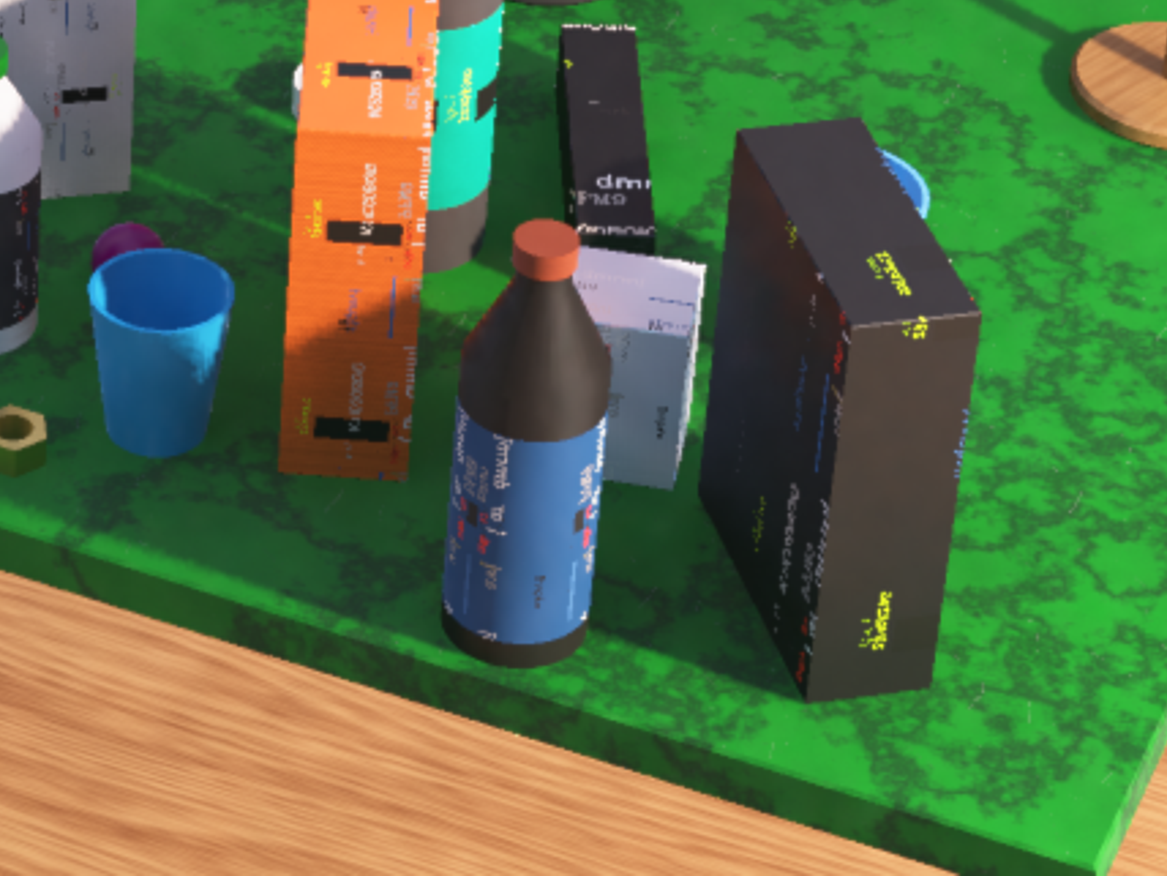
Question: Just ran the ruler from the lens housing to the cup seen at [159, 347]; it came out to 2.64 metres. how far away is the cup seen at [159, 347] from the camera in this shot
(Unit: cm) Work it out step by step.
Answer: Depth ≈ 264.0 cm (your figure)
No estimate is needed, so the answer is 264.0 cm.
